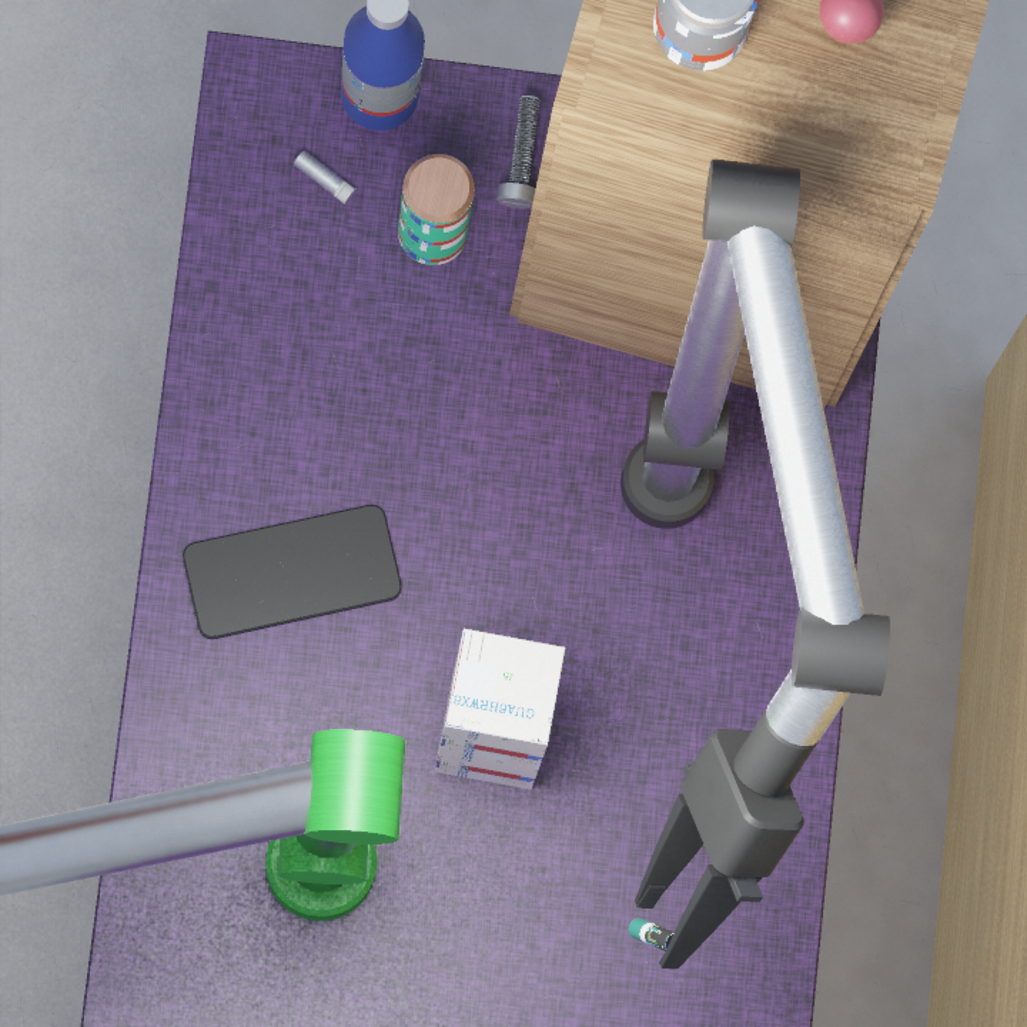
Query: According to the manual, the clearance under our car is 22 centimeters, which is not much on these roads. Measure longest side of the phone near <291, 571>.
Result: 15 centimeters
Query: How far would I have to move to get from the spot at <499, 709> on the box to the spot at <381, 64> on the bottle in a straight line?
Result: 50 centimeters
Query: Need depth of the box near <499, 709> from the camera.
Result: 365 centimeters
